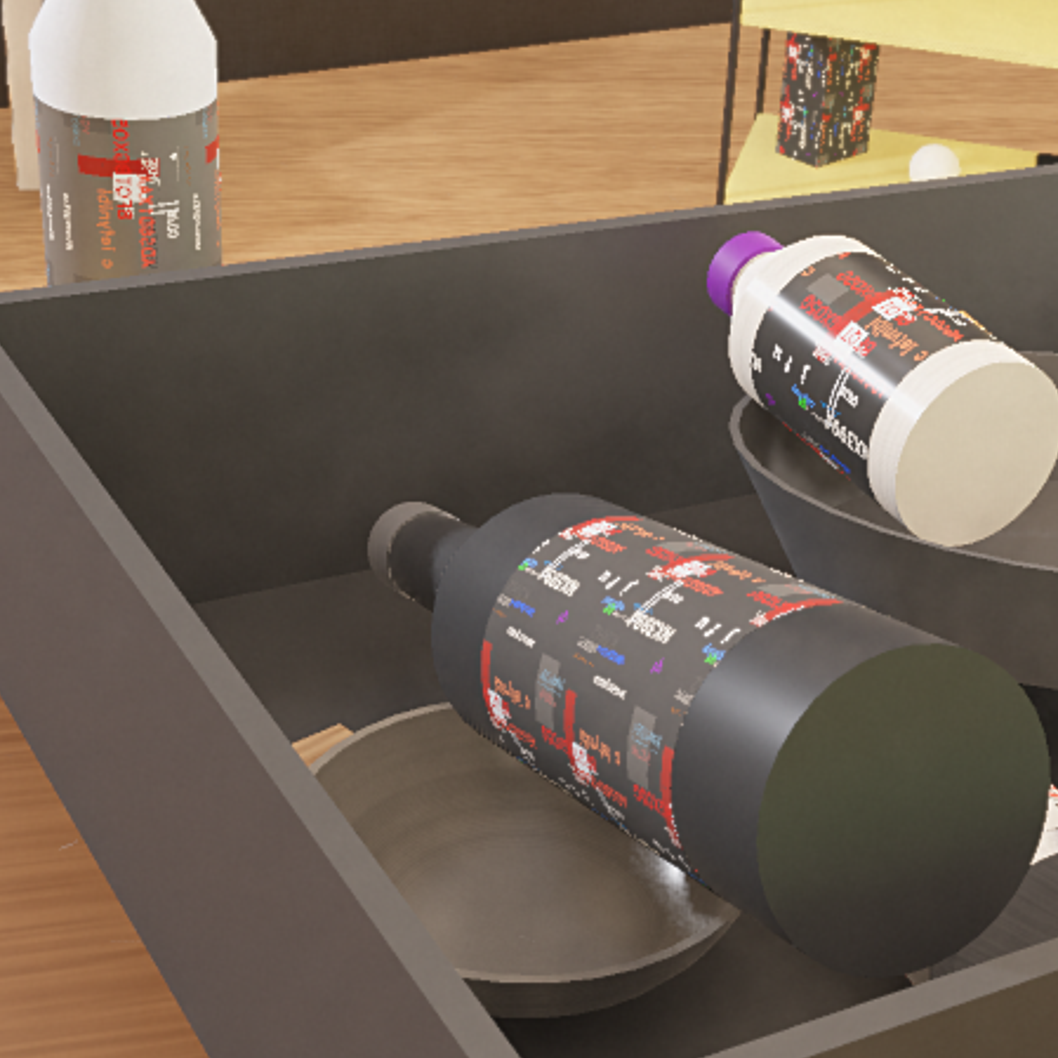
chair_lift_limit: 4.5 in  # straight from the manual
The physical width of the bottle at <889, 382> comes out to 2.3 in.
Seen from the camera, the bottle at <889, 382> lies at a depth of 27.1 in.
